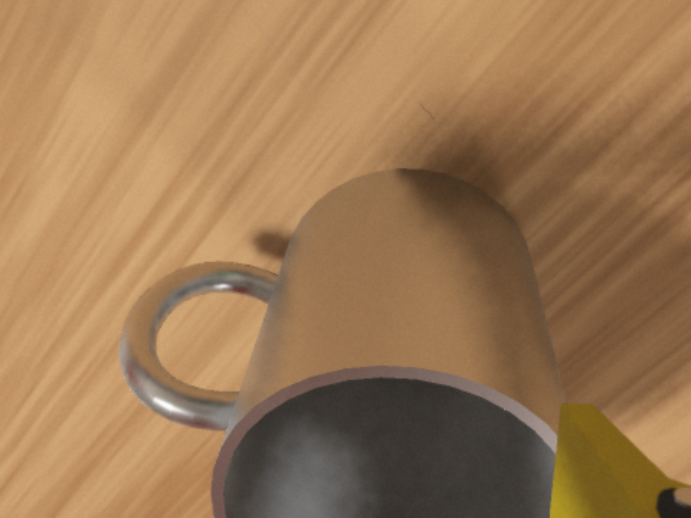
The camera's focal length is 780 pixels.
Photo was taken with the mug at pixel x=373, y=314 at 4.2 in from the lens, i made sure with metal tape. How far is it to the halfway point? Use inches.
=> 2.1 in
